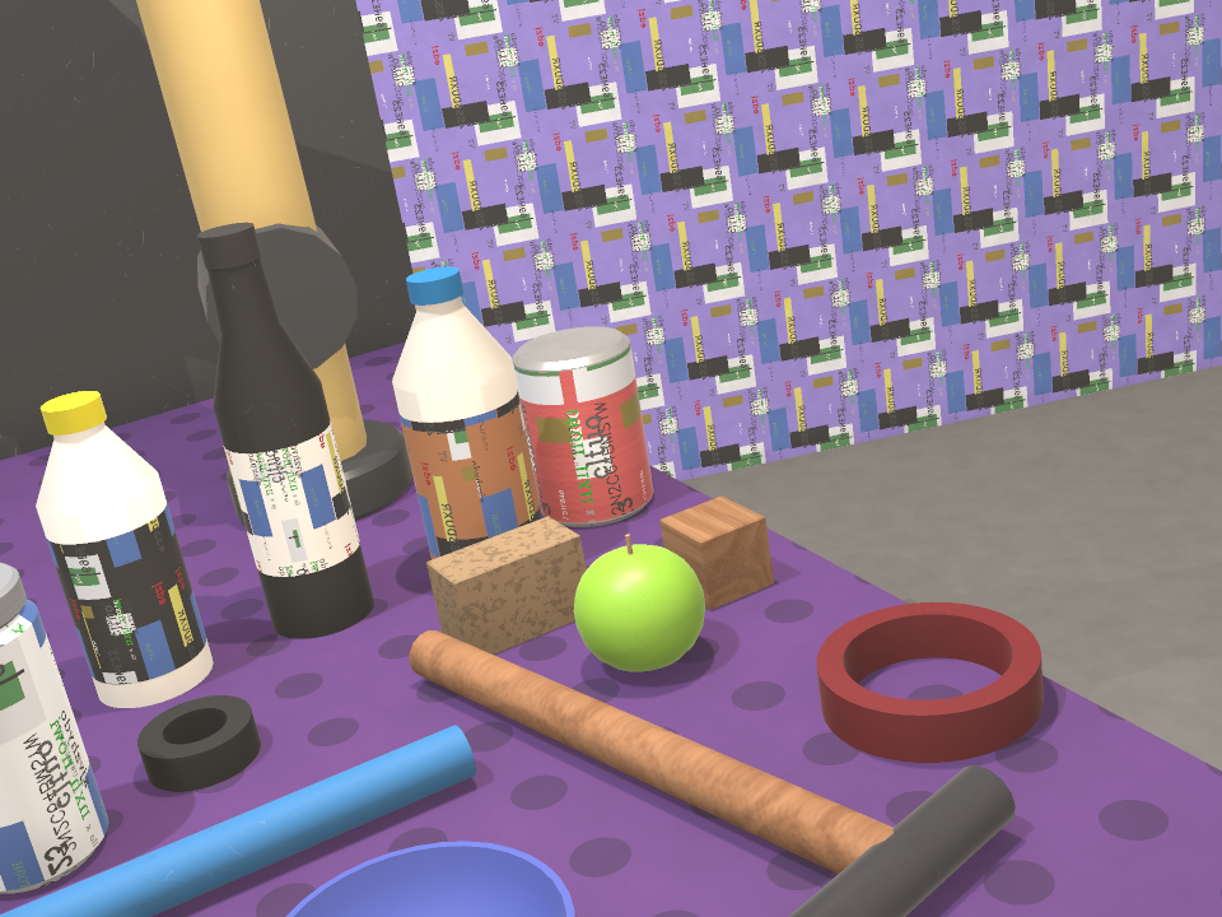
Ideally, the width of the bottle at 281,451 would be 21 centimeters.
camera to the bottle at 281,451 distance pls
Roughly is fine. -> About 79 centimeters from the camera.
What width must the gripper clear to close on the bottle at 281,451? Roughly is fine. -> Around 6 centimeters across.
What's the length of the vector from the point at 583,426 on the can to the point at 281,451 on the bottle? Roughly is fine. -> roughly 19 centimeters
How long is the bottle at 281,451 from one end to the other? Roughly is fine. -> Around 23 centimeters, longest side.
